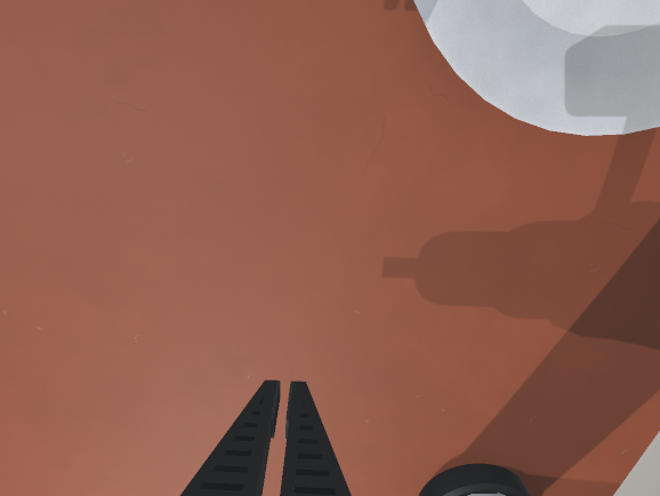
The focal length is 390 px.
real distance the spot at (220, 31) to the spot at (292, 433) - 19 cm
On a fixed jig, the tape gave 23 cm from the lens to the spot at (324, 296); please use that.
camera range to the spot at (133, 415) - 26 cm
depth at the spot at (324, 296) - 23 cm
